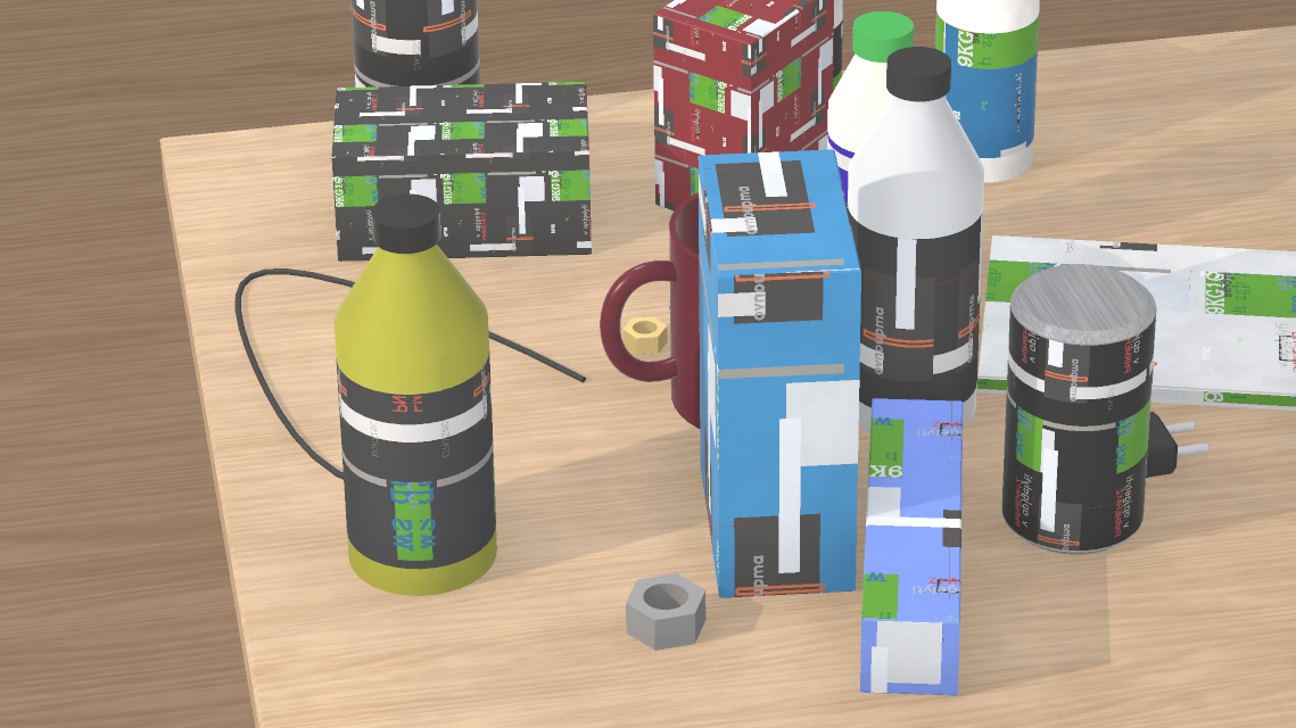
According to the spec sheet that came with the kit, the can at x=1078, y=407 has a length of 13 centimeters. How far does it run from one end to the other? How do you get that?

Physical span ≈ 13.0 cm (given)
No estimate is needed, so the answer is 13.0 cm.
